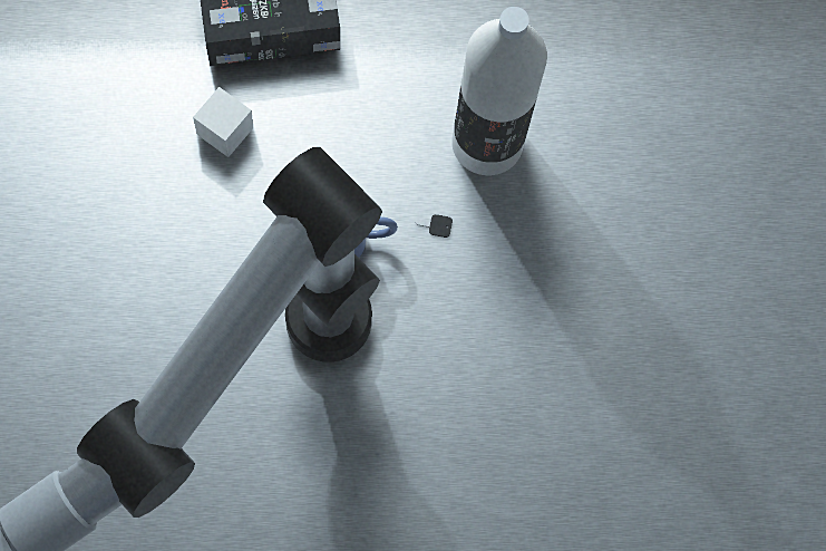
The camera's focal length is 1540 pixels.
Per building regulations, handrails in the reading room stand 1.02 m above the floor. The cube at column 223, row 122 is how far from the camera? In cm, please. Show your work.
Physical span ≈ 6.3 cm
Opposite edges: (203, 104), (243, 138)
Span in the image = sqrt((243 - 203)^2 + (138 - 104)^2) = 52 px
Distance = focal length * physical span / span in the image = 1540 * 6.3 / 52 = 186.6 cm
